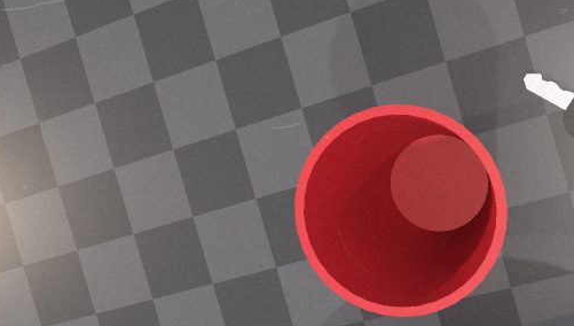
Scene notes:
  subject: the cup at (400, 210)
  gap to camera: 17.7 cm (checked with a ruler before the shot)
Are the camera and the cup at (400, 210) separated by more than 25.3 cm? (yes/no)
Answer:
no
